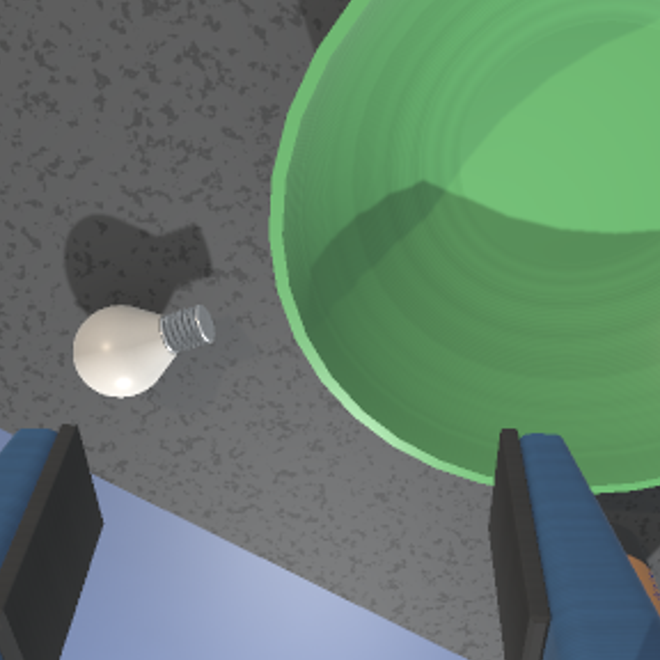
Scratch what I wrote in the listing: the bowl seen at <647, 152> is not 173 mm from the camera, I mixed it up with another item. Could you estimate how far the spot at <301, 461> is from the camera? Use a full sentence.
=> The spot at <301, 461> sits 308 mm from the camera.
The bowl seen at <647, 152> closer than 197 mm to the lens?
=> no
